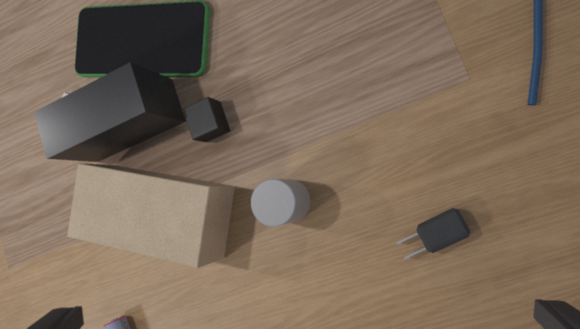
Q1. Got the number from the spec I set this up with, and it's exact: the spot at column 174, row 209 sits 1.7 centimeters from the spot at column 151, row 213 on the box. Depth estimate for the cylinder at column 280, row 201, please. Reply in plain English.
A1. Depth: 27.8 centimeters.

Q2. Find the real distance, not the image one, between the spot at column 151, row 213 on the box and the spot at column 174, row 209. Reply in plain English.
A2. Based on your figure, 1.7 centimeters.

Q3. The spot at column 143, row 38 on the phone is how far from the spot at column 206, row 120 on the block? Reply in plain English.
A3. Straight line: 9 centimeters.

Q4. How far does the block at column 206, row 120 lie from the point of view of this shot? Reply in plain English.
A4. It's 31.1 centimeters away.

